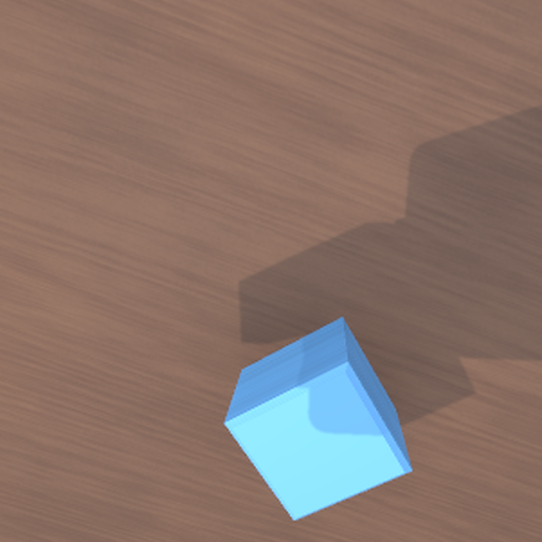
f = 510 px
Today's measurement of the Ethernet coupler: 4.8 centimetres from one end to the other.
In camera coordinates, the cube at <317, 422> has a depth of 9.8 centimetres.
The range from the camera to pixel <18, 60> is 11.6 centimetres.
